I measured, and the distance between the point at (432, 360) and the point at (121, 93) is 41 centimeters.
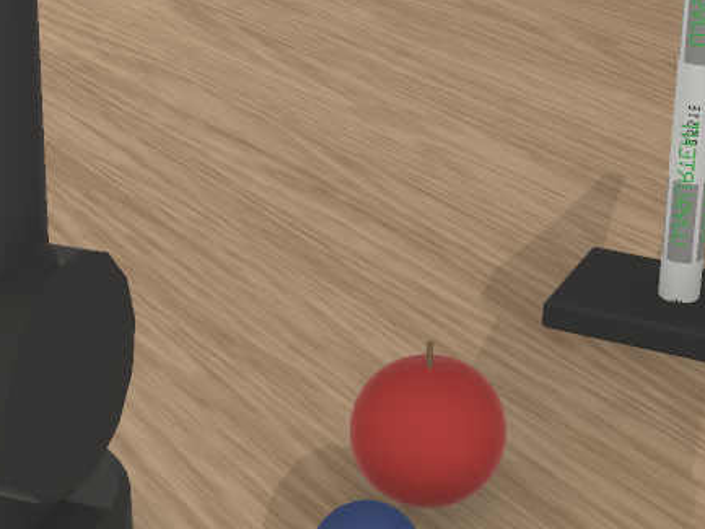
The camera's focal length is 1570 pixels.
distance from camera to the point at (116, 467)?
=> Around 45.4 centimeters.
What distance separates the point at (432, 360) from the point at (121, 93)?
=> 41 centimeters.
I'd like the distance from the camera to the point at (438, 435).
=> Around 45.8 centimeters.
